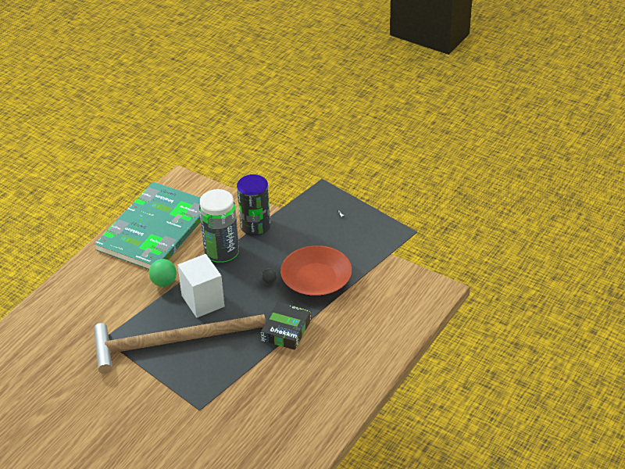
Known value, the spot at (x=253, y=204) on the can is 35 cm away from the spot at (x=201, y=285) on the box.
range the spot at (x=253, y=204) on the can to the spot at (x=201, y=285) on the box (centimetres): 35
